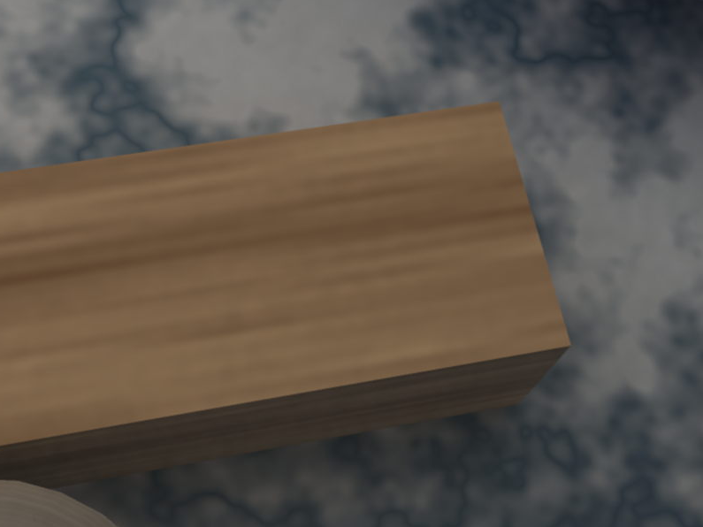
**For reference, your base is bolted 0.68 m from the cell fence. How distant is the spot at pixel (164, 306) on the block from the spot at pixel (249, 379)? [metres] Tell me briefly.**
roughly 0.02 m

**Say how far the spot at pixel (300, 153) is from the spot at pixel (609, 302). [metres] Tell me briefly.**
The distance is about 0.078 m.

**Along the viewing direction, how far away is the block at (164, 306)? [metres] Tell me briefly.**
Looks like 0.309 m.

